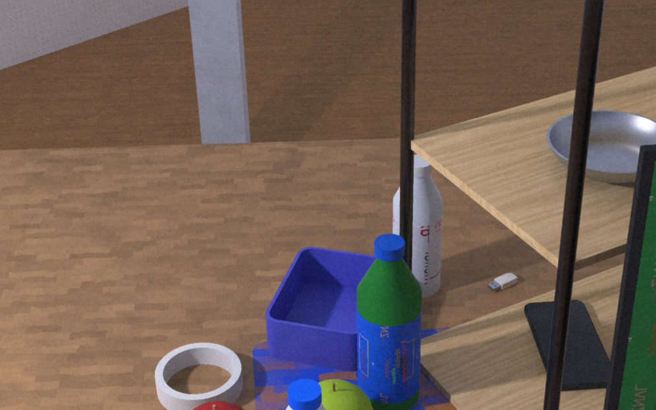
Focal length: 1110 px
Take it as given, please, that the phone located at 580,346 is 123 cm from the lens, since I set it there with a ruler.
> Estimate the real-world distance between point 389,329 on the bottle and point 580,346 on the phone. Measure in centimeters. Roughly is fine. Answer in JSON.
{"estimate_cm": 25}
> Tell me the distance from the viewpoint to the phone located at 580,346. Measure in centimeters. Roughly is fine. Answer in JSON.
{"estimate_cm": 123}
